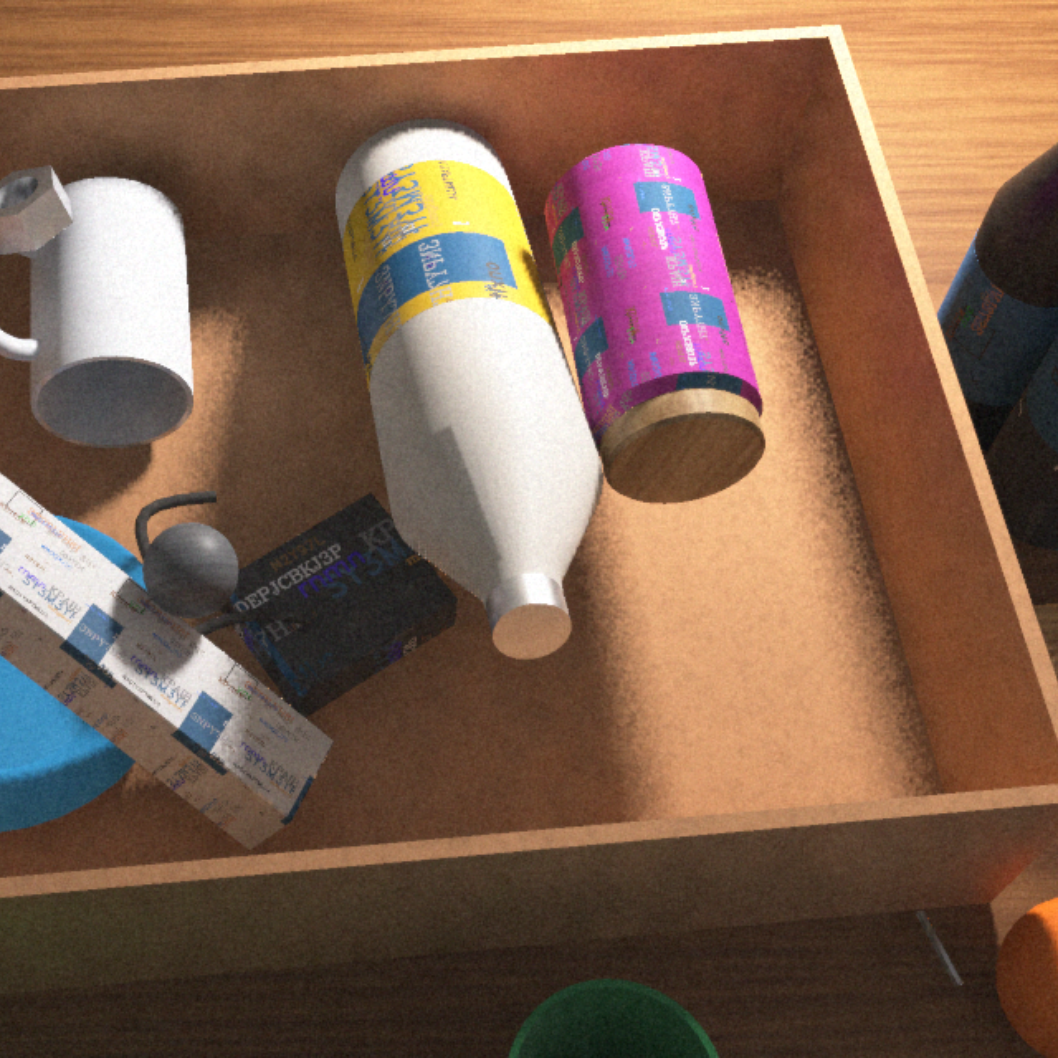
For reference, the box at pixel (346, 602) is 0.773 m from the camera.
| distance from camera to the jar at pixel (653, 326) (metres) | 0.702 |
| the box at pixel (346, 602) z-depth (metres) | 0.773 |
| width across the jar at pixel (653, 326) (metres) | 0.07 |
